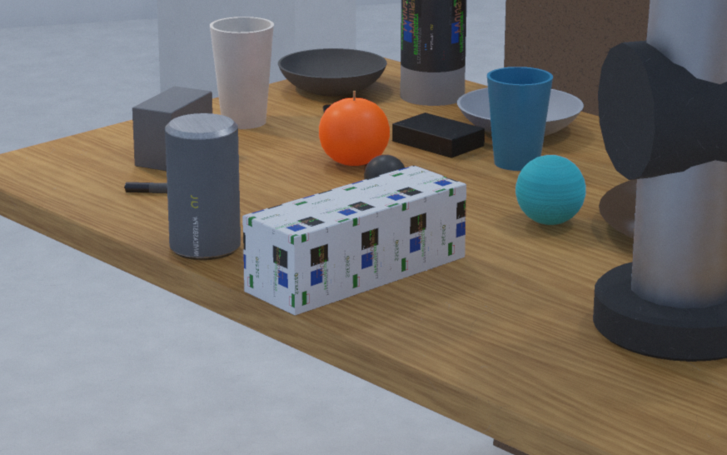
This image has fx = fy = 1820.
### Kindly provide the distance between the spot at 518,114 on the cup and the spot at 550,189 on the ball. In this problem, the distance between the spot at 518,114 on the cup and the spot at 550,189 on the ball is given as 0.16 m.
0.16 m

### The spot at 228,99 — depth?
1.81 m

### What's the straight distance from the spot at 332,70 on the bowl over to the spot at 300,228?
0.63 m

